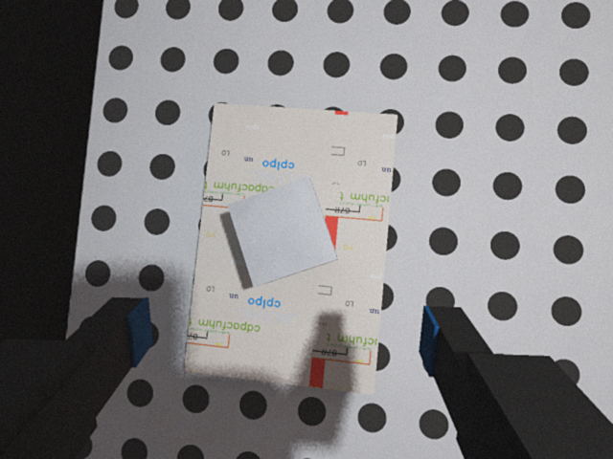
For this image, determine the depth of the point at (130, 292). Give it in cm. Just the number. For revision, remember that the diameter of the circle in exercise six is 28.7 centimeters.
35.6

